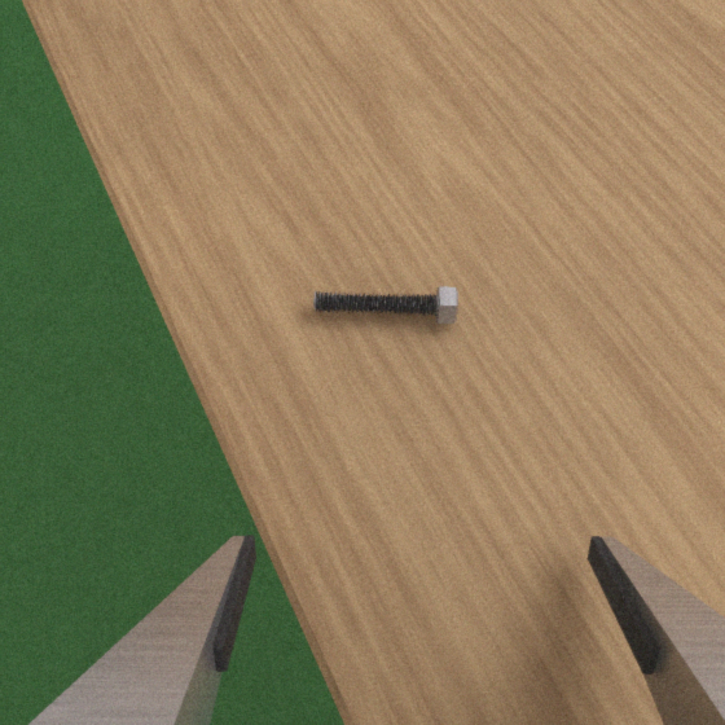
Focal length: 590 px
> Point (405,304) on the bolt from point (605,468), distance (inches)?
approximately 2.5 inches
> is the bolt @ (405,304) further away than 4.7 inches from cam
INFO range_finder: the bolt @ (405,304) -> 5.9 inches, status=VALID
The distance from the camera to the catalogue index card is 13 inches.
yep
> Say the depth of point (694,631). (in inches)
approximately 3.7 inches
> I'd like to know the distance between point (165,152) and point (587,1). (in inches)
approximately 6.2 inches
